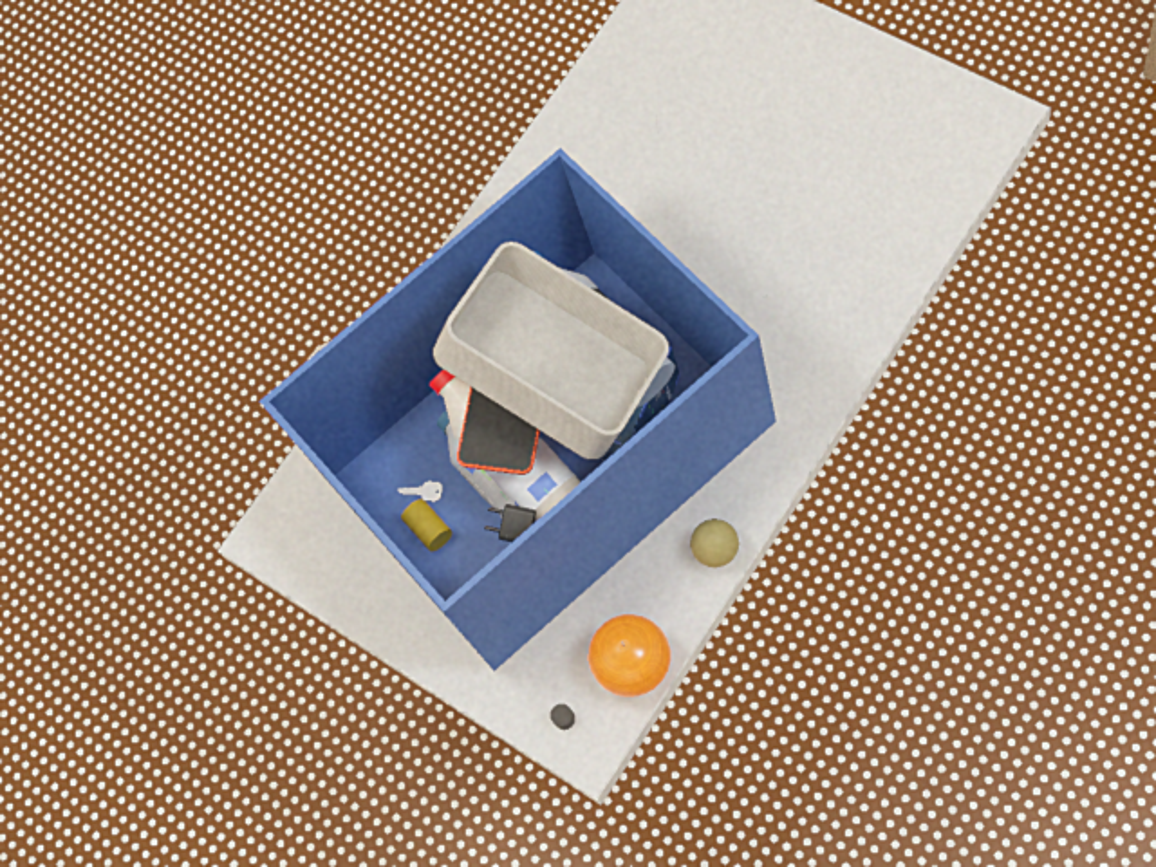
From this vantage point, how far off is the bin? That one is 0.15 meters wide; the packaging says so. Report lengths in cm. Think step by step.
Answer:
Real span = 15.0 cm (given)
Endpoints: (465, 295), (637, 404)
Span in the image = √((637 - 465)² + (404 - 295)²) = 204 px
Focal length ≈ 1880 px
Depth = focal length × real span / span in the image = 1880 × 15.0 / 204 = 138.2 cm
